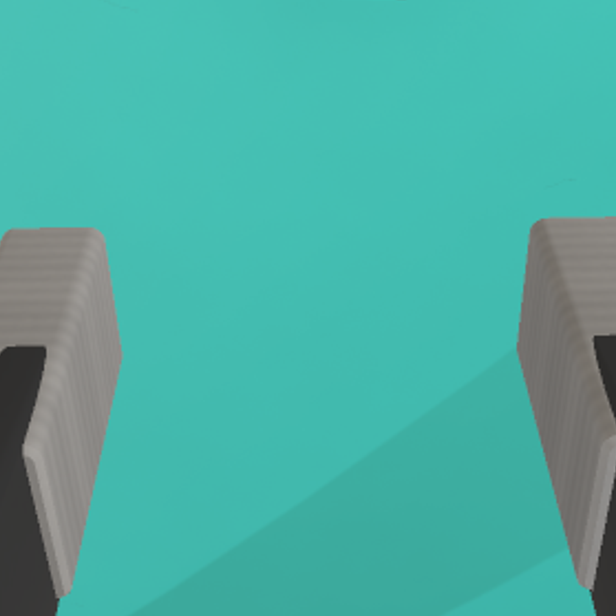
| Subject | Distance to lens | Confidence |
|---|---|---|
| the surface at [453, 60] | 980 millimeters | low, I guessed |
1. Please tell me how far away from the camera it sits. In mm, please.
242 millimeters
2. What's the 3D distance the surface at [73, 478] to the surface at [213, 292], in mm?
196 millimeters
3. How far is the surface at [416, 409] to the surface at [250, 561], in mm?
82 millimeters
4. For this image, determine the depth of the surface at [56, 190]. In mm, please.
259 millimeters
